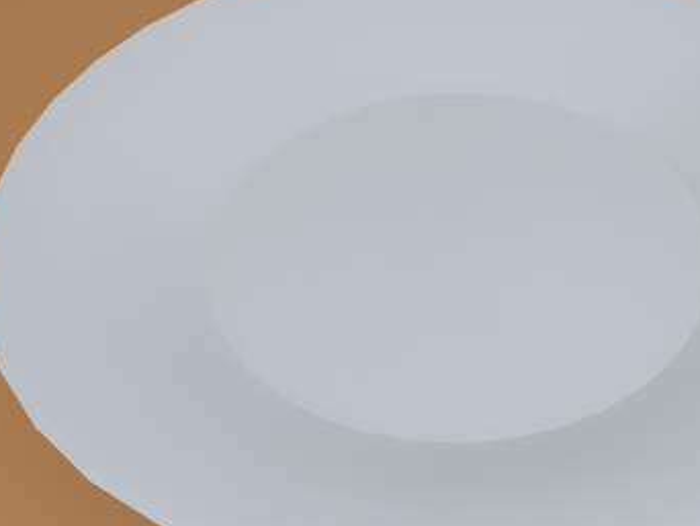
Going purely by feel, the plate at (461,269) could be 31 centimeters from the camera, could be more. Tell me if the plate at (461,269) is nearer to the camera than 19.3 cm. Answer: no
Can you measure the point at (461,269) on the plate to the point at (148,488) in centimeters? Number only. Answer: 7.8
